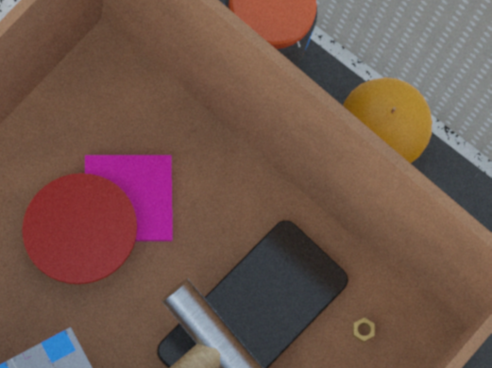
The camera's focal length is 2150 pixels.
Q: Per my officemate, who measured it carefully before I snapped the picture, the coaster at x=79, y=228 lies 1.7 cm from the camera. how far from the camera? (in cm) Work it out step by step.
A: 1.7 cm can't be right, so I'll go by the picture.
Real size: about 9.0 cm
Opposite edges: (28, 254), (130, 203)
Apparent size = sqrt((130 - 28)^2 + (254 - 203)^2) = 114 px
Depth = focal length * real size / apparent size = 2150 * 9.0 / 114 = 169.7 cm
